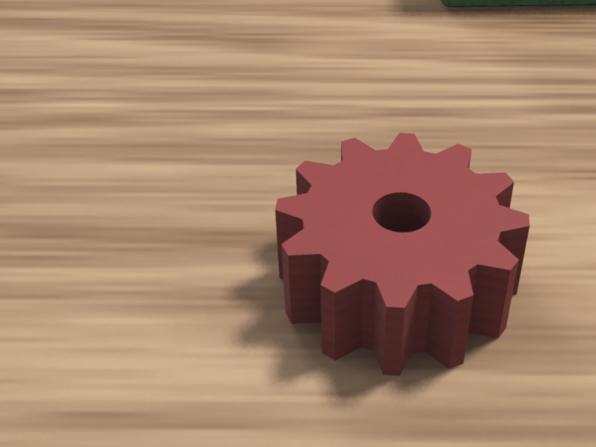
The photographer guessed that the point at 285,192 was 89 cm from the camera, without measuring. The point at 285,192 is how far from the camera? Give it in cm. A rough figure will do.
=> 25
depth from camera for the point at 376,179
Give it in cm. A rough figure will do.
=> 21
